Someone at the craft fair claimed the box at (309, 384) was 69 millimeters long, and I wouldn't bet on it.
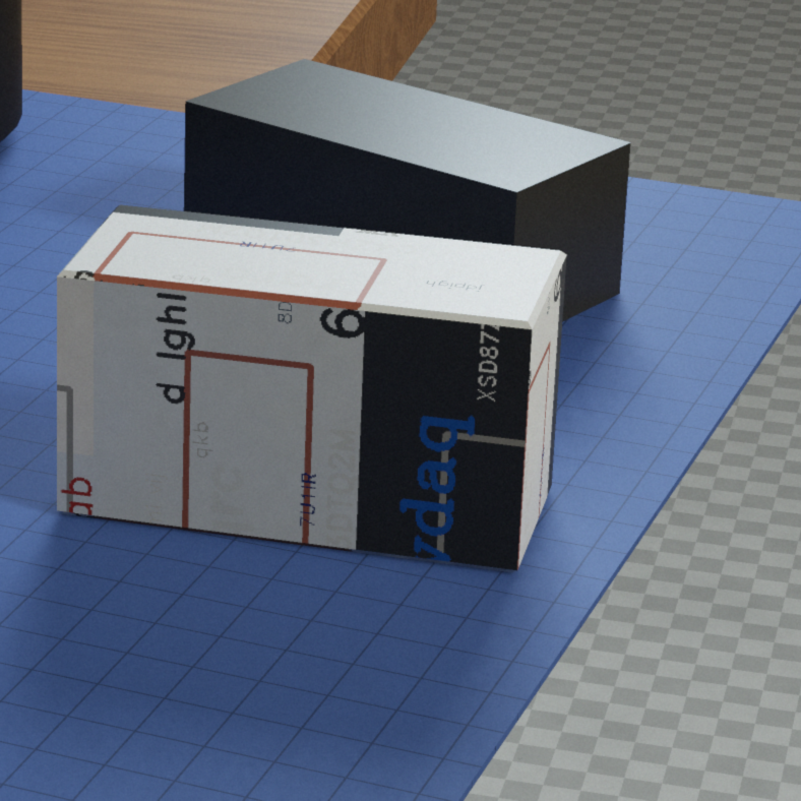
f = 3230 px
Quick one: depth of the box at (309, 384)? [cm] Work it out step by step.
True span ~ 6.9 cm
Opposite edges: (57, 361), (555, 413)
Apparent span = sqrt((555 - 57)**2 + (413 - 361)**2) = 501 px
Distance = focal length * true span / apparent span = 3230 * 6.9 / 501 = 44.5 cm
